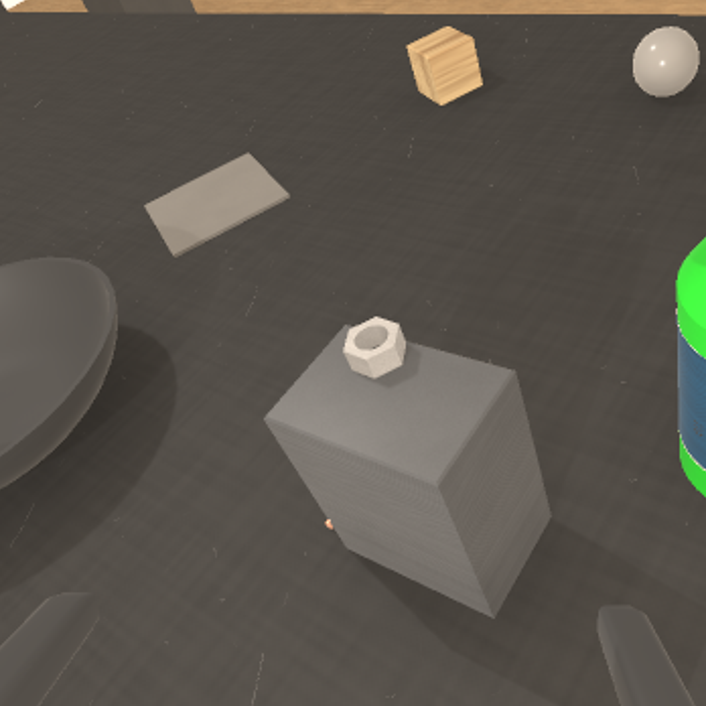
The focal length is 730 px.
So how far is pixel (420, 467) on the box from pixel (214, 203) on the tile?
35.1 cm
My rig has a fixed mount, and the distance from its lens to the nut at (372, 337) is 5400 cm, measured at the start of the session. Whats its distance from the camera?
Roughly 22.8 cm. The 5400 cm figure must have the wrong number or unit.
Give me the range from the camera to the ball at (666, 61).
40.1 cm
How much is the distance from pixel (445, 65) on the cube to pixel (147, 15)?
51.9 cm
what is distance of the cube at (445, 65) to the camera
49 cm
